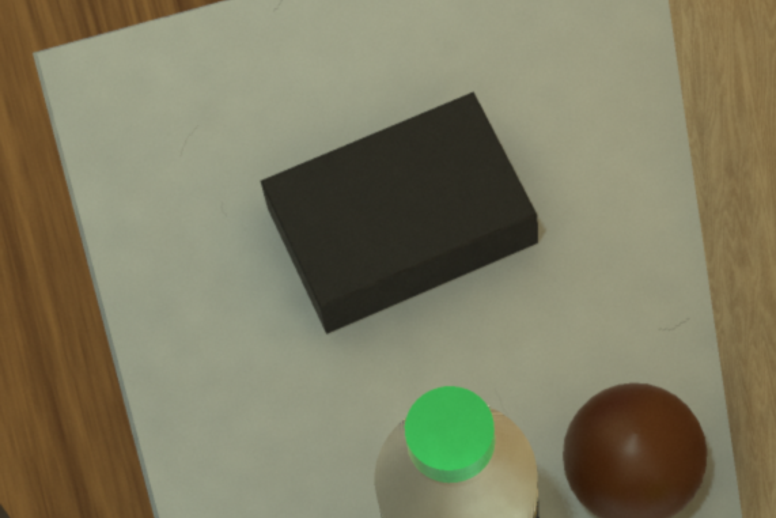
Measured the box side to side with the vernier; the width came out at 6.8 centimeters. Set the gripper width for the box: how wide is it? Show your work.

Actual span ~ 6.8 cm, as given
No estimate is needed, so the answer is 6.8 cm.
